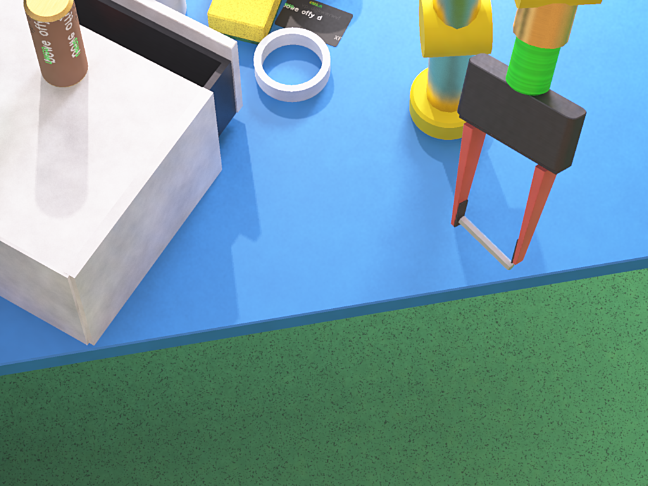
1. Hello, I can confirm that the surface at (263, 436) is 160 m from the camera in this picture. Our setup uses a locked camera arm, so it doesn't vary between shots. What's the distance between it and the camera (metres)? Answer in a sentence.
Roughly 3 m. The 160 m figure must have the wrong number or unit.
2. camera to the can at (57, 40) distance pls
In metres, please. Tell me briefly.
Approximately 1.92 m.
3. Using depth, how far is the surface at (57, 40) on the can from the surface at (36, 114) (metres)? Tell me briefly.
Estimated: 0.11 m.
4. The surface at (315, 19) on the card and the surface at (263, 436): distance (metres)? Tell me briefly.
Looks like 0.97 m.
